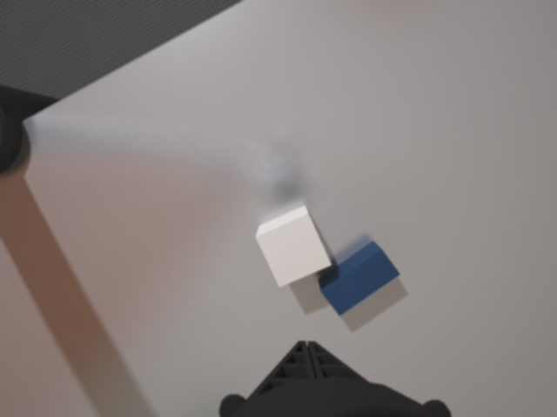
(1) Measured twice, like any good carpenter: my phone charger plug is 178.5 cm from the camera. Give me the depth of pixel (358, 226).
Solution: 33.8 cm
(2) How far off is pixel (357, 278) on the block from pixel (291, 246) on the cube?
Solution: 6.6 cm
